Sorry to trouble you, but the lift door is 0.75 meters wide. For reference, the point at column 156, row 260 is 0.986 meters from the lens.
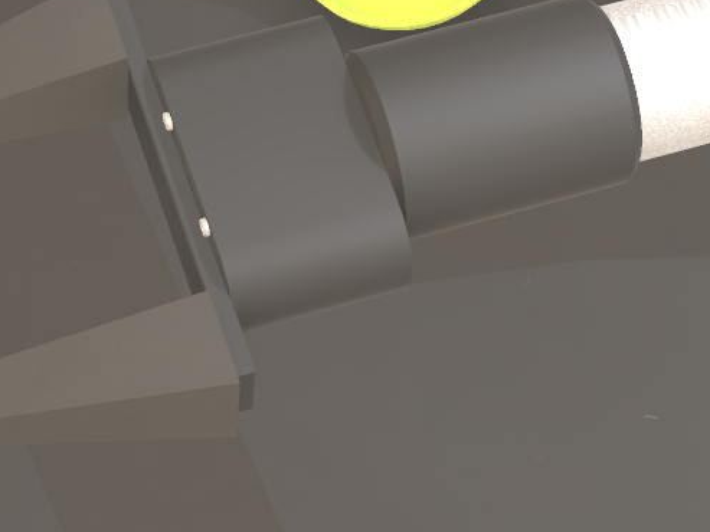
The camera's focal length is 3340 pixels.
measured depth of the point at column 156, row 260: 0.986 meters
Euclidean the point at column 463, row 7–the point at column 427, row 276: 0.087 meters
